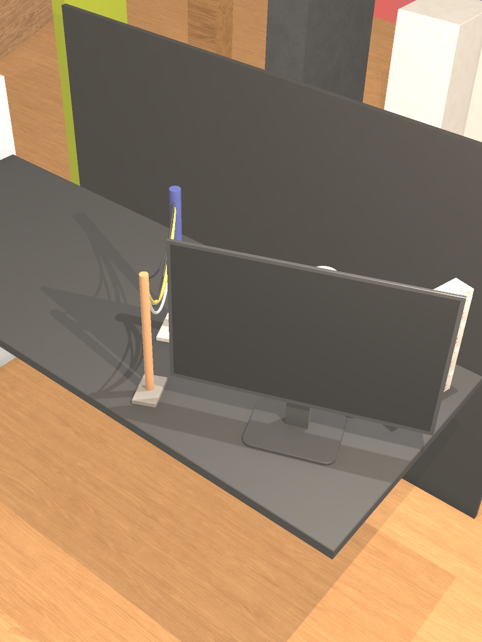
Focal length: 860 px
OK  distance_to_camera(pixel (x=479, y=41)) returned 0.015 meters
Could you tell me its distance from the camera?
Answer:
About 4.56 meters, going by the photo. Is 0.015 meters a typo?
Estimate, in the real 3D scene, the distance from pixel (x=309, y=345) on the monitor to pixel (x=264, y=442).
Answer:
The distance is about 0.28 meters.
